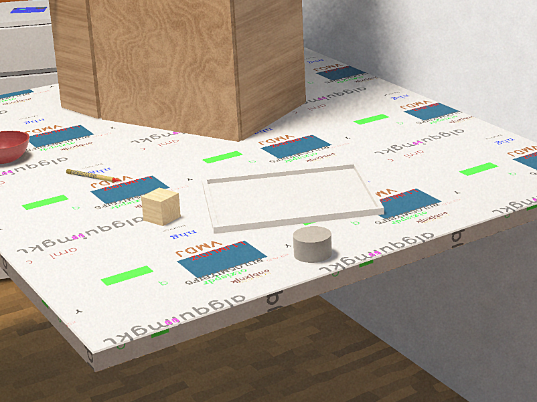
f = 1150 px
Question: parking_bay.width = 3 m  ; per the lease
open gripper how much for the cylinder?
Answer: about 0.05 m

